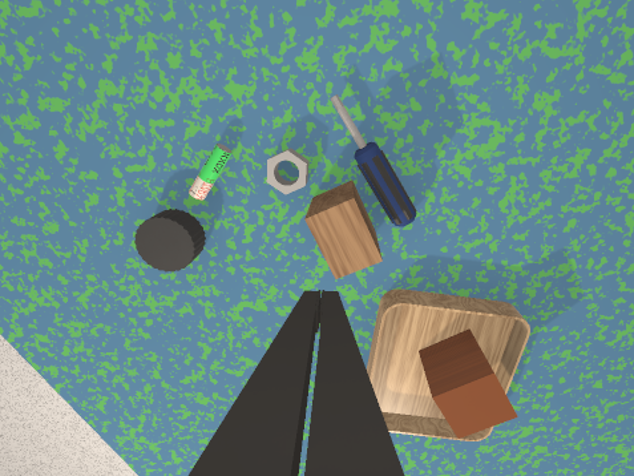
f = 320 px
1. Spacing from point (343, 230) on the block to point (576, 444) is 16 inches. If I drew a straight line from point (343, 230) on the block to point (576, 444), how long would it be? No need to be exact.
16 inches.
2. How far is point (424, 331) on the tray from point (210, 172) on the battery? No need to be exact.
10 inches.
